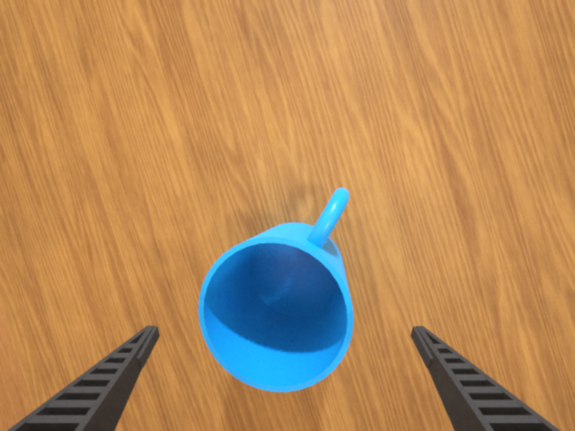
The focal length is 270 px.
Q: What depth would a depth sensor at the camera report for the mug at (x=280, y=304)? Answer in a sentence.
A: It's 23.4 centimeters away.
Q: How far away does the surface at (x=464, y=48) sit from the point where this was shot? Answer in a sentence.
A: The surface at (x=464, y=48) sits about 20.5 centimeters away.
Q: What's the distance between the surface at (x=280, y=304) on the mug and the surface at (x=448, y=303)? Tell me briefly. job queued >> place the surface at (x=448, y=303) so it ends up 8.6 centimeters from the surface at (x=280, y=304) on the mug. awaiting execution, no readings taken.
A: Roughly 13.6 centimeters.
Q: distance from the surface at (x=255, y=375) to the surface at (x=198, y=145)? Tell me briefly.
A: Estimated: 18.8 centimeters.
